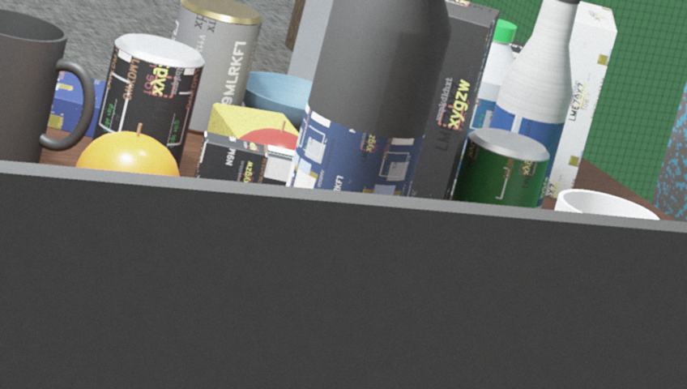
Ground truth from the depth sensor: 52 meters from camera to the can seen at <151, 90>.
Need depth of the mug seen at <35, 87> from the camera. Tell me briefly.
Around 2.13 meters.
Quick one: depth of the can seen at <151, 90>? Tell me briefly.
That 52 meters doesn't fit this picture. I'd estimate 2.17 meters.
